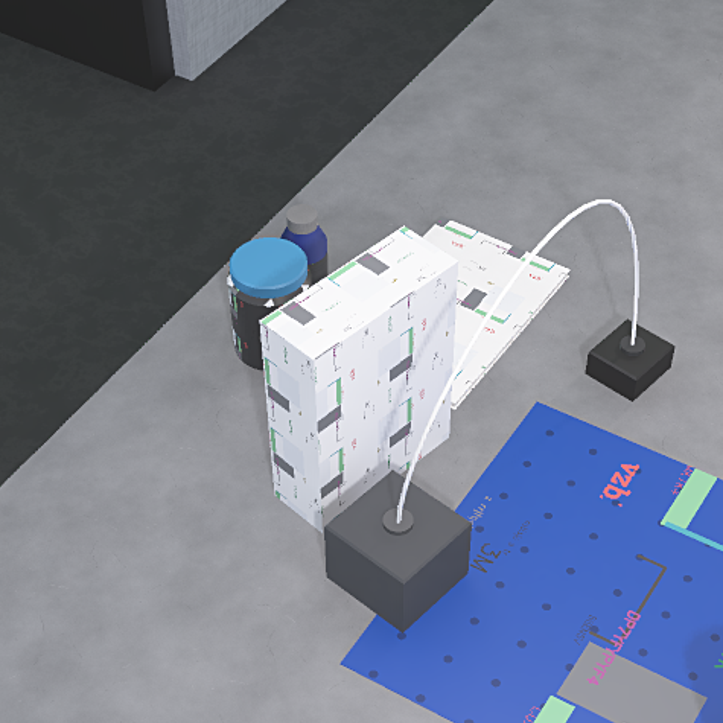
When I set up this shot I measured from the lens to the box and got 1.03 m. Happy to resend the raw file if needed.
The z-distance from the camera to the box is 1.03 m.
